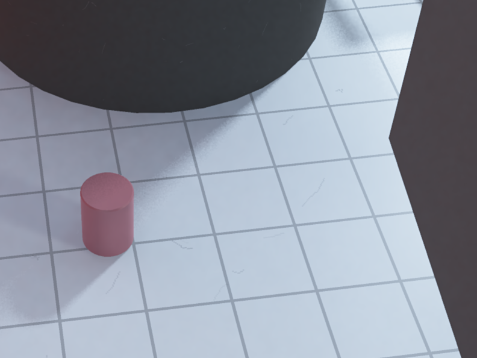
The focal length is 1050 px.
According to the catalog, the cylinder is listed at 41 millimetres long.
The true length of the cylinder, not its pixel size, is 41 millimetres.
